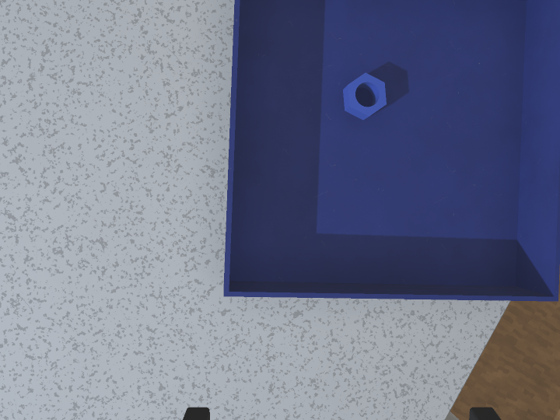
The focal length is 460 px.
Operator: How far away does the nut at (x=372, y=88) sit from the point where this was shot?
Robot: about 39.7 cm
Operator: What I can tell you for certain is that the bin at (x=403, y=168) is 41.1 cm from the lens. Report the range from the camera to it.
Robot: 41.1 cm
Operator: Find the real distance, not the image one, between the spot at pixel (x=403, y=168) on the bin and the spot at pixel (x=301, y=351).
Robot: about 18.6 cm
